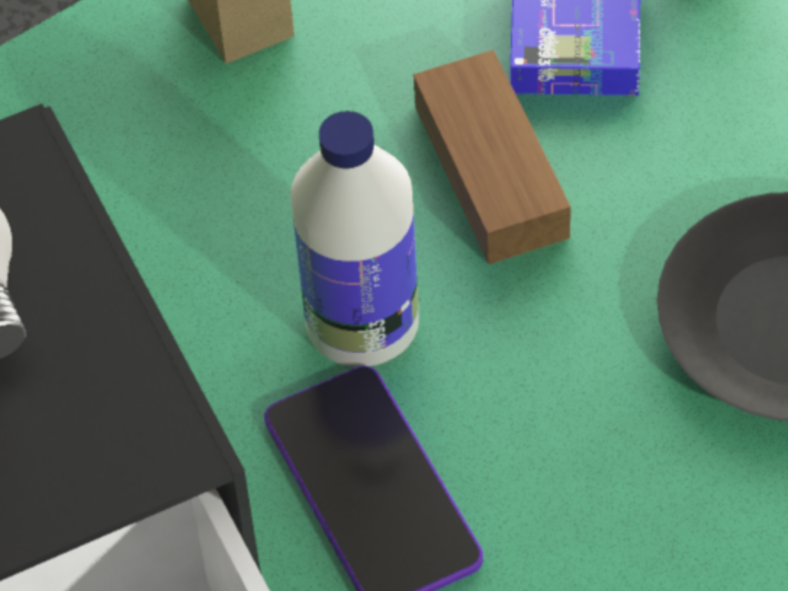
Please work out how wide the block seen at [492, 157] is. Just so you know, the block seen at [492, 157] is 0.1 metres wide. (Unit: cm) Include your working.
Real span = 10.0 cm (your figure)
Answer: 10.0 cm
